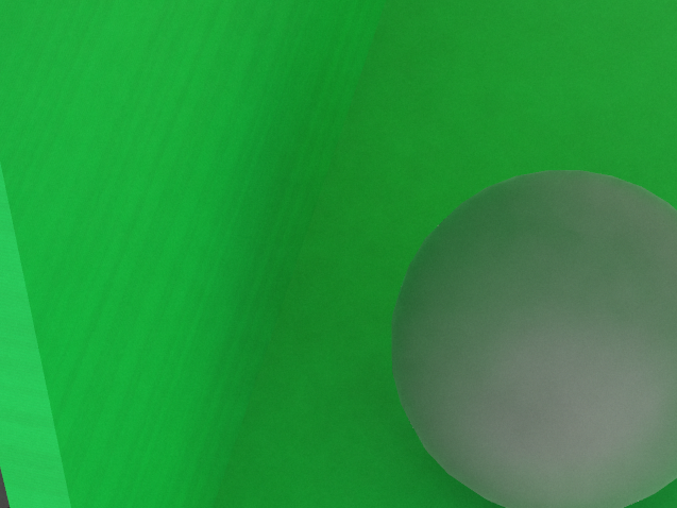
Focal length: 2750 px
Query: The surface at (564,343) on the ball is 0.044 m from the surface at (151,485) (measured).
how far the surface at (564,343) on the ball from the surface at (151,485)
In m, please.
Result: 0.044 m
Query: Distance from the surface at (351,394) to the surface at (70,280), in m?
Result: around 0.087 m
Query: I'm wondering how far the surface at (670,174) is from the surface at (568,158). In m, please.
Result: around 0.013 m
